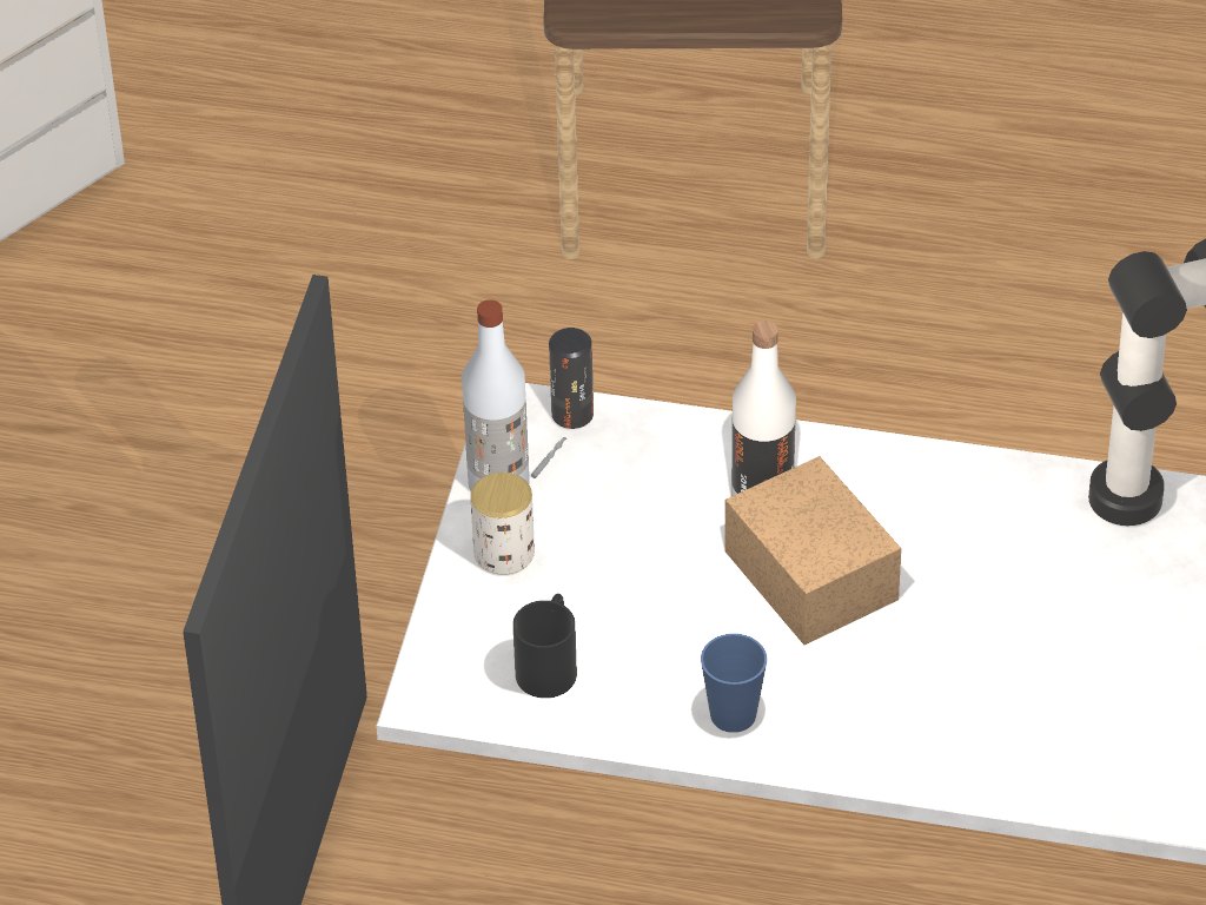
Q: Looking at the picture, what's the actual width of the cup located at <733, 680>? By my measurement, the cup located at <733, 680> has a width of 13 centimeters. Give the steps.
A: Physical size = 13.0 cm (as stated)
Answer: 13.0 cm
